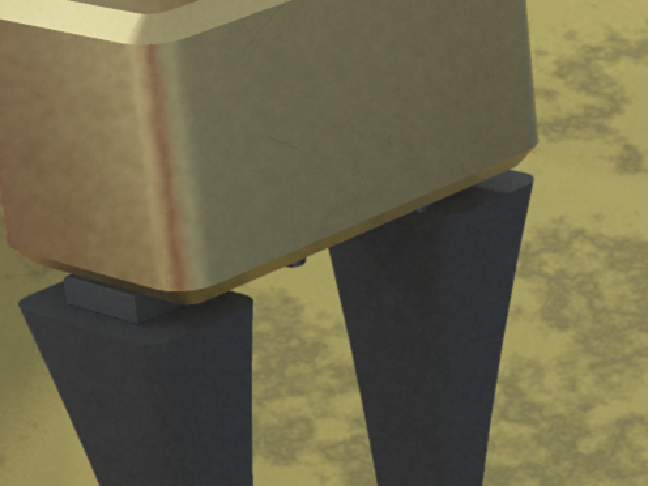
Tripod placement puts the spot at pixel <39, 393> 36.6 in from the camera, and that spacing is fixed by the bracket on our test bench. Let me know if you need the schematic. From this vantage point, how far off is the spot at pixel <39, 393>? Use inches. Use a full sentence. The distance between the lens and the spot at pixel <39, 393> is 36.6 in.
